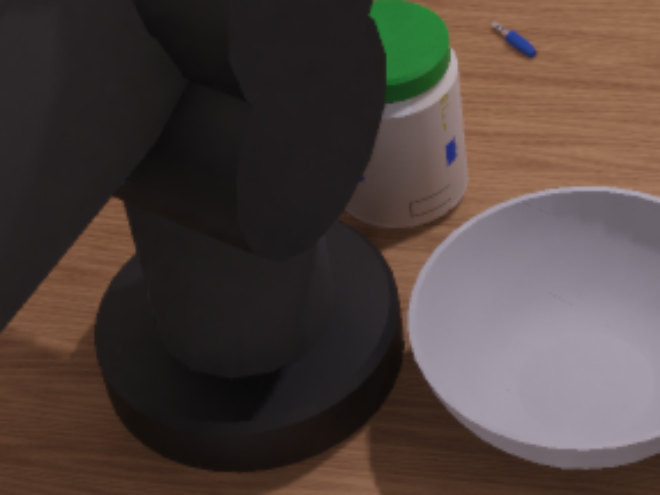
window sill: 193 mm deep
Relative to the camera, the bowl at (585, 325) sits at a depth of 973 mm.
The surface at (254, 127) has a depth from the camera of 799 mm.
